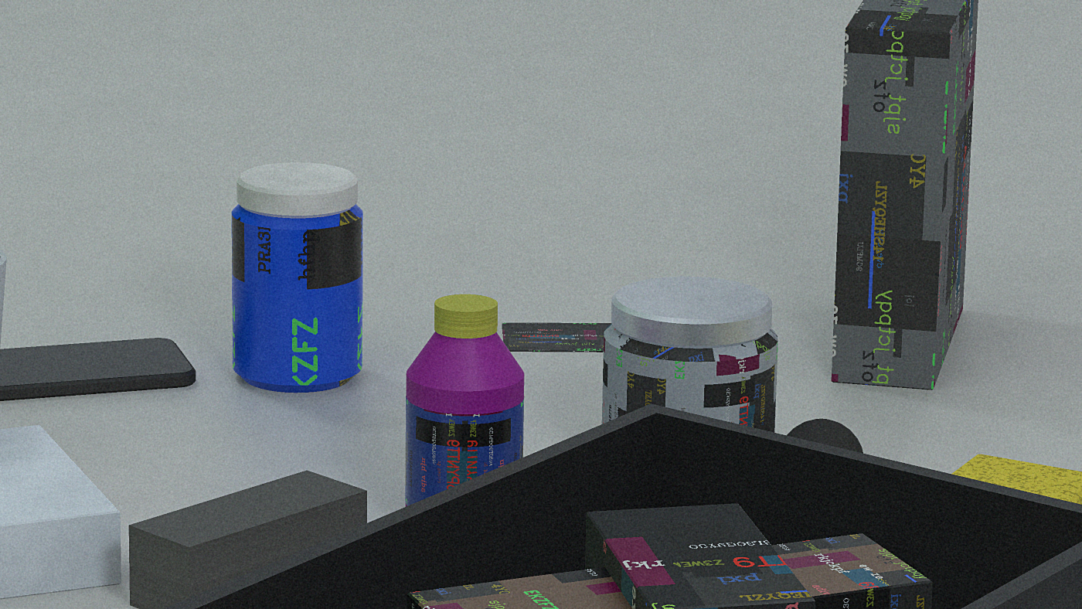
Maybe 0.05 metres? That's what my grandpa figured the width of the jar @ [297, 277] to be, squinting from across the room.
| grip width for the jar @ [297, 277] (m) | 0.07 |
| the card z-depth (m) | 2.14 |
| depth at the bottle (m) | 1.79 |
